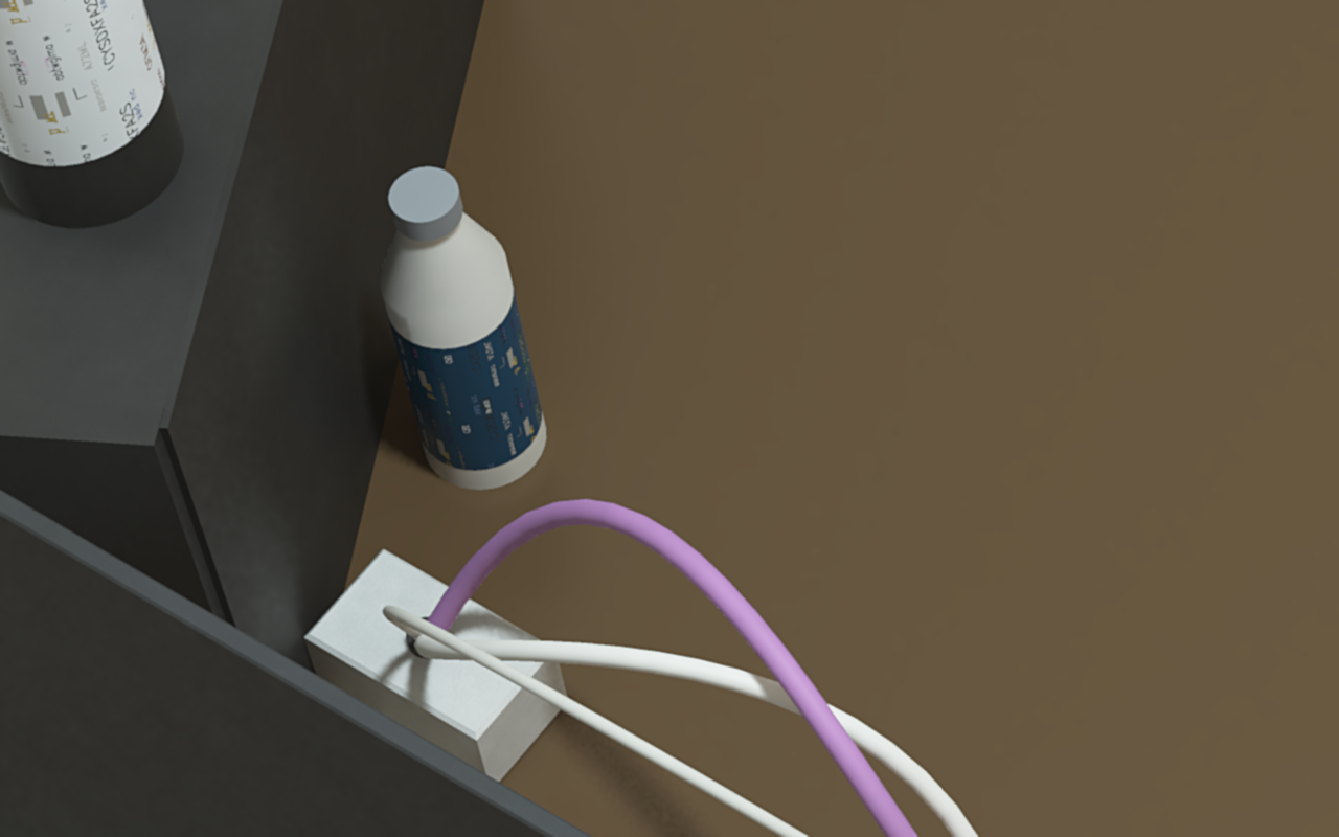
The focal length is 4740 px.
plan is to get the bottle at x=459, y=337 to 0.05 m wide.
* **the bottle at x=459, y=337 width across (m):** 0.06
